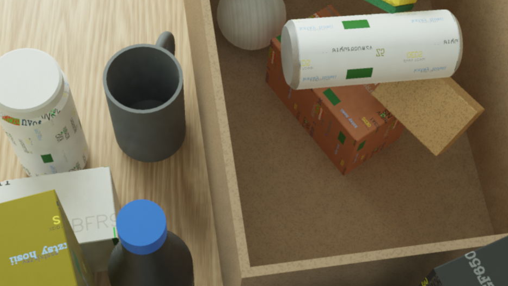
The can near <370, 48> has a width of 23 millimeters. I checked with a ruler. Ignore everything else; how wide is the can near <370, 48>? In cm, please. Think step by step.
Physical size = 2.3 cm, as given
There's nothing to calculate: the width is 2.3 cm.
